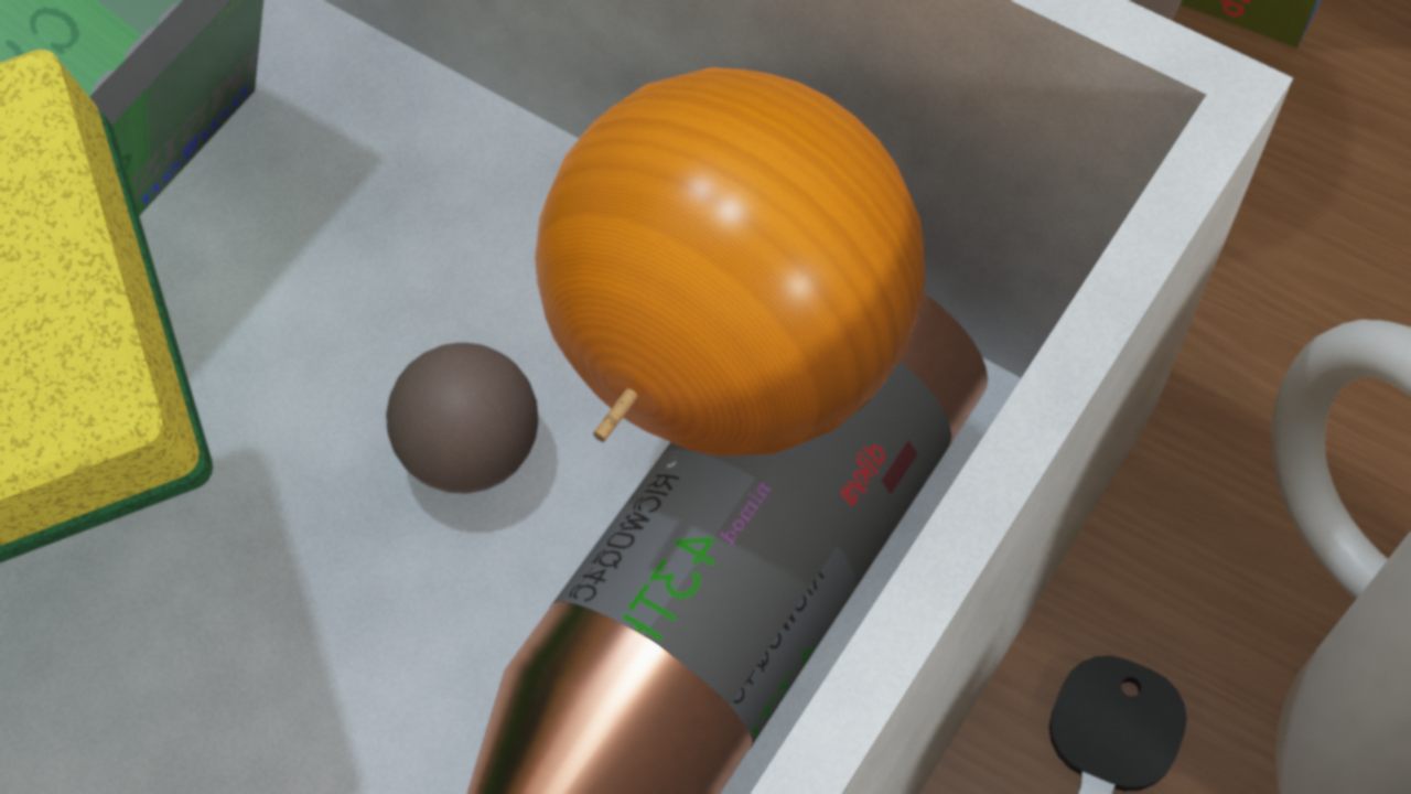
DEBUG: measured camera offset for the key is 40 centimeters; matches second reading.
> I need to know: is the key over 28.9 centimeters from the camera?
yes
